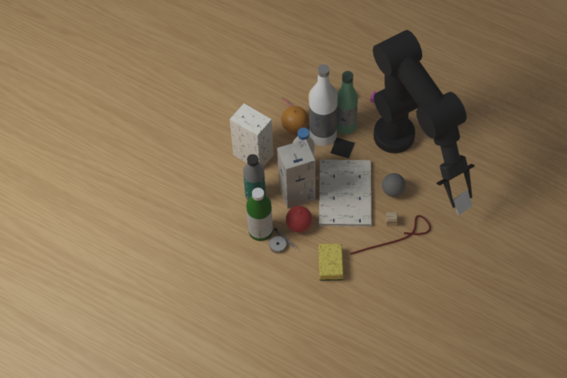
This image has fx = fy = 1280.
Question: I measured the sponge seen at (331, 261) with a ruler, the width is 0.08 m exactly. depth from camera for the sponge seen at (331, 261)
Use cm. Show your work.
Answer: Physical size ≈ 8.0 cm (from the question)
Opposite edges: (319, 262), (342, 261)
Size in pixels = √((342 − 319)² + (262 − 261)²) = 23 px
Depth = focal length × physical size ÷ size in pixels = 1280 × 8.0 ÷ 23 = 445.2 cm
